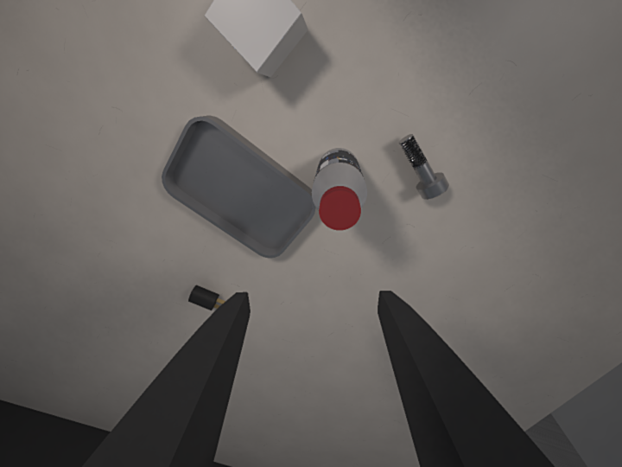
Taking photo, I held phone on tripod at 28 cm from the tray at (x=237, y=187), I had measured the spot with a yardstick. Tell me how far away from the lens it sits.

28 cm

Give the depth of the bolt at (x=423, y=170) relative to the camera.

approx. 24.1 cm

